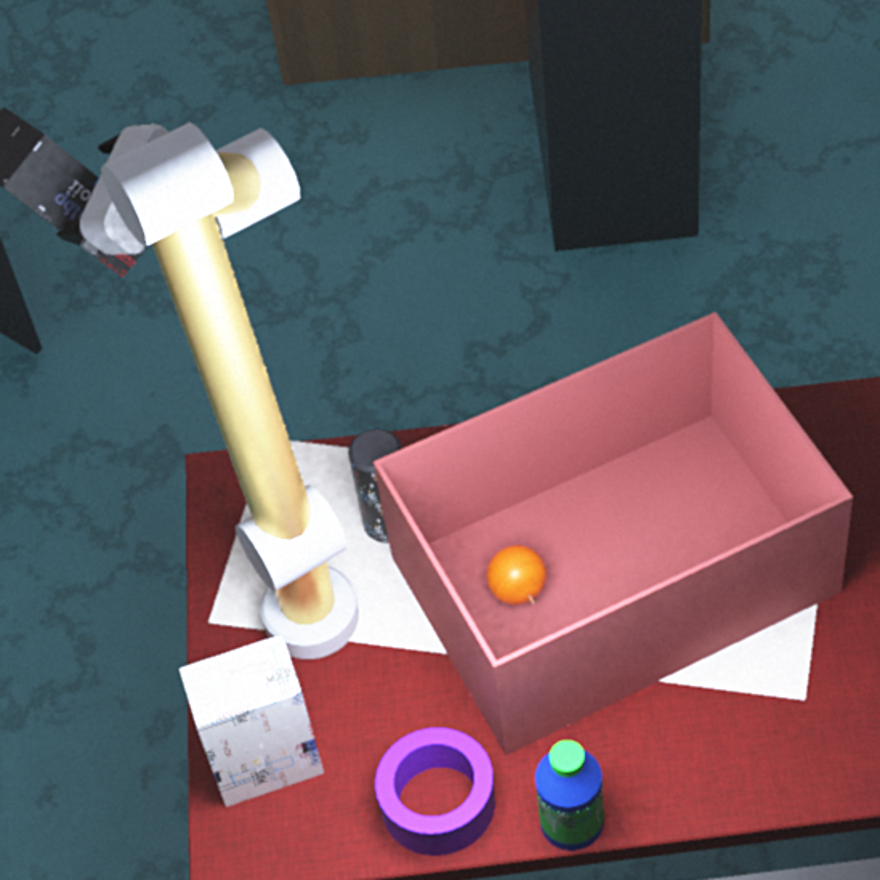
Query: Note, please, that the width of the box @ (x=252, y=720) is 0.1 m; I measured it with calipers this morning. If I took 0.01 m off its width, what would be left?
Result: 0.09 m
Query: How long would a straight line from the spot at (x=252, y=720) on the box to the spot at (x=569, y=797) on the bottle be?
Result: Approximately 0.31 m
